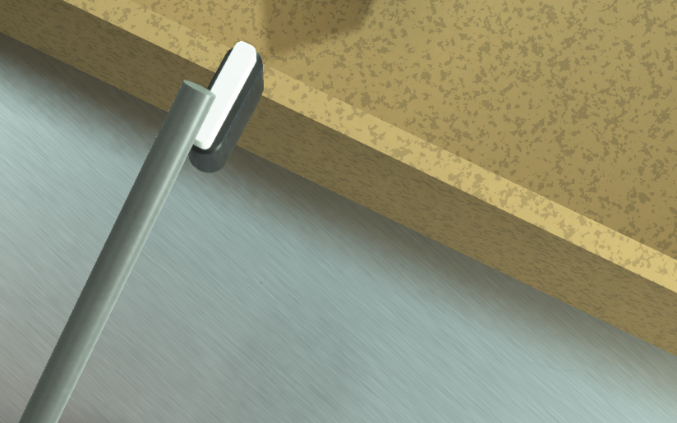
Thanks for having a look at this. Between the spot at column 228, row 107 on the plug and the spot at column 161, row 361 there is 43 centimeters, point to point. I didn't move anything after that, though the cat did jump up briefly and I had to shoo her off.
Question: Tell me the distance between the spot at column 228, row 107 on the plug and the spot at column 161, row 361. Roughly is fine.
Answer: 43 centimeters

